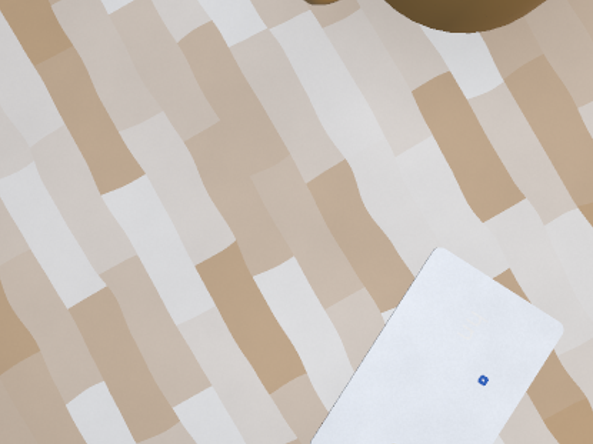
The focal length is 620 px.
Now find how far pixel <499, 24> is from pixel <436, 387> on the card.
13 centimetres
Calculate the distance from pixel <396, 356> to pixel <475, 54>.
11.1 centimetres
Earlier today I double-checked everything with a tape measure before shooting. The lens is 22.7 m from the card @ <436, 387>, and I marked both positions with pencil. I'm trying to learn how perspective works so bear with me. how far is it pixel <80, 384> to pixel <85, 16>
13.2 centimetres
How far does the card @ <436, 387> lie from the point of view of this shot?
About 22.7 centimetres, going by the photo. Is 22.7 m a typo?
